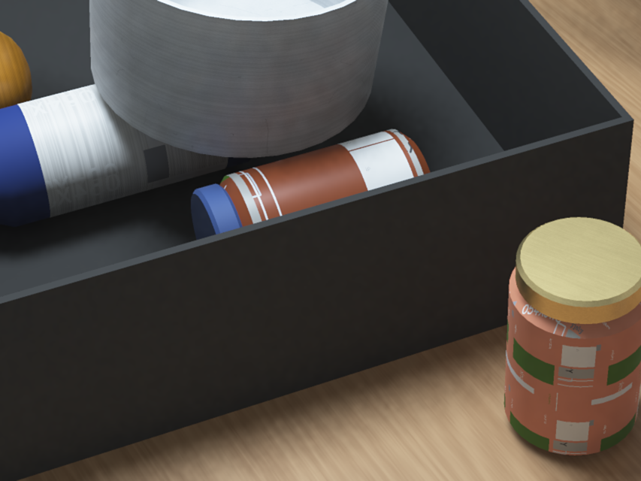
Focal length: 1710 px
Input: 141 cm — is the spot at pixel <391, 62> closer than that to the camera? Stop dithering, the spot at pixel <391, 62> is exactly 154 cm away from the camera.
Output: no
